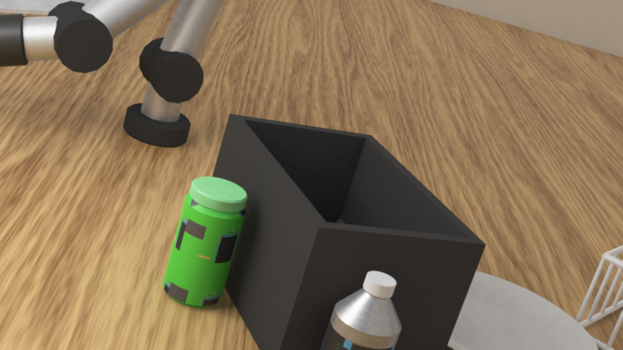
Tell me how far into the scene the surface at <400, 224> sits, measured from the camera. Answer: about 122.1 centimeters
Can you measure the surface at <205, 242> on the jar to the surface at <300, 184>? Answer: about 24.4 centimeters
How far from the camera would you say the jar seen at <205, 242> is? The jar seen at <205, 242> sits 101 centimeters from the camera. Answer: 101 centimeters
